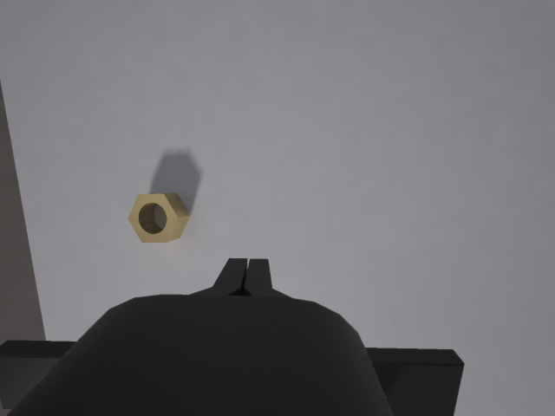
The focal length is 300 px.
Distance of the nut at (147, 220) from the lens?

25.2 cm

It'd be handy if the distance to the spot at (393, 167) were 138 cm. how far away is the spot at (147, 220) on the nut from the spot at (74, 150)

9.9 cm

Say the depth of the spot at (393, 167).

22 cm

